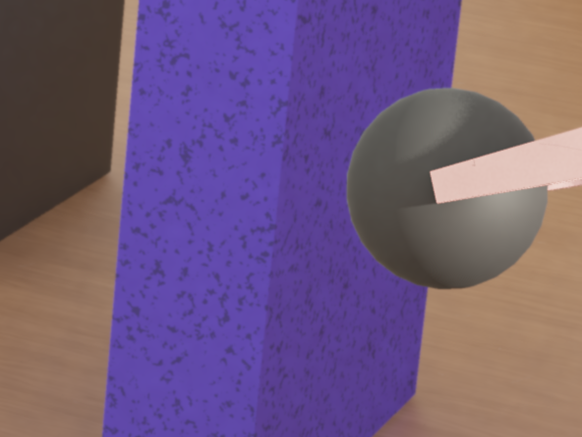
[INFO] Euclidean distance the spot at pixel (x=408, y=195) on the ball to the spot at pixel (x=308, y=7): 190.3 cm.
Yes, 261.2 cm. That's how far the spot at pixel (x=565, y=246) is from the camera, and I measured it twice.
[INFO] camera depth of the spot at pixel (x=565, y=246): 261.2 cm.
